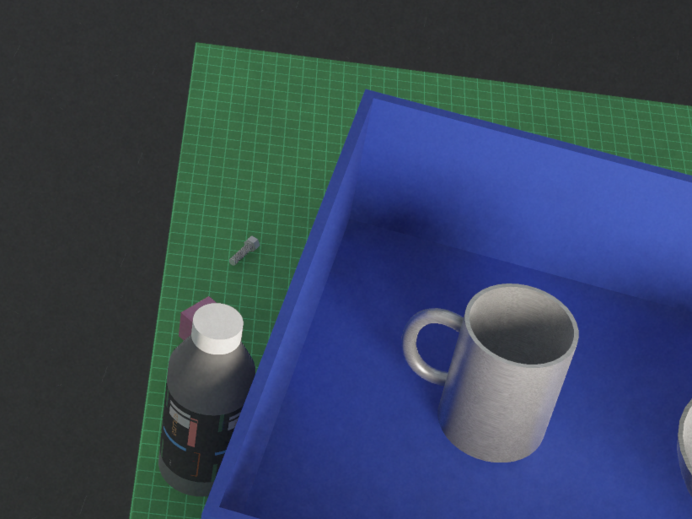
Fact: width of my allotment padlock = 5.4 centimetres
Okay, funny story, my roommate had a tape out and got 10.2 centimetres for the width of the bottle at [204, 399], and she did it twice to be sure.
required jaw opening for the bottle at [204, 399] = 10.2 centimetres.
